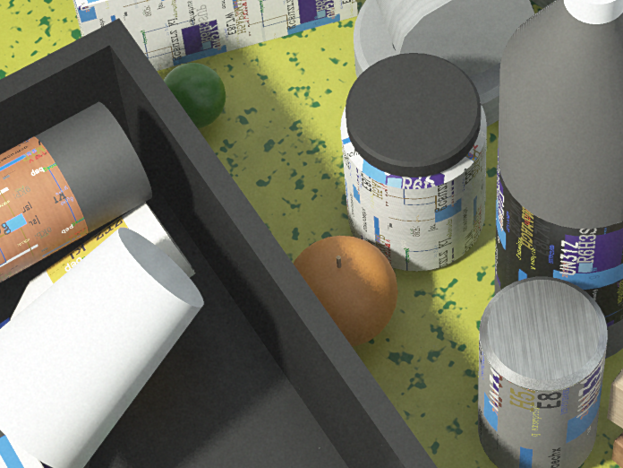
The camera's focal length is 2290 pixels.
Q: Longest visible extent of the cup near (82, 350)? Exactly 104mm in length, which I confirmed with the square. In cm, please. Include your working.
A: Real size: about 10.4 cm (given)
So the length is 10.4 cm.
